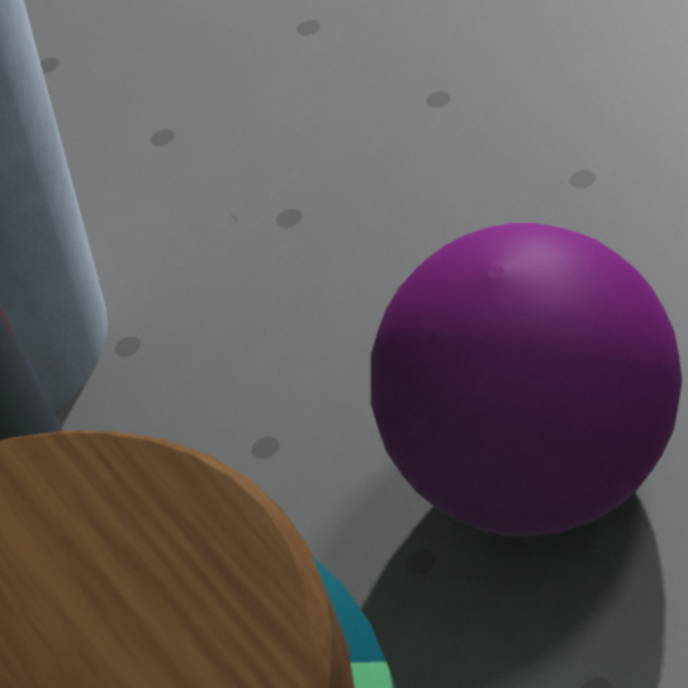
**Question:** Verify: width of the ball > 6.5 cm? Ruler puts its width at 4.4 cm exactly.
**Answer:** No

